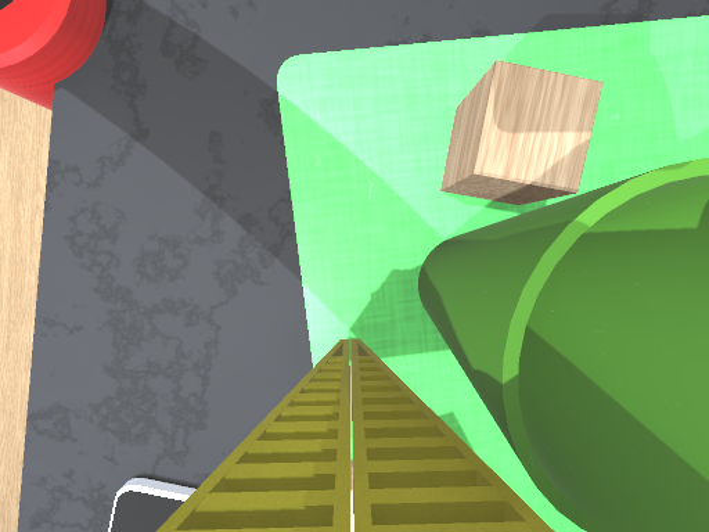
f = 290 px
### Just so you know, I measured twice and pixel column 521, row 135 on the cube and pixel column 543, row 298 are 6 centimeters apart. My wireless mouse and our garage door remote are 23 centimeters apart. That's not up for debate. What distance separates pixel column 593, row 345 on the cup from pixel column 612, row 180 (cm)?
8.5 centimeters

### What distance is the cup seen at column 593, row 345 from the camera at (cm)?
8.9 centimeters

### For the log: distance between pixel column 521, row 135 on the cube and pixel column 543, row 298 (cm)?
6 centimeters

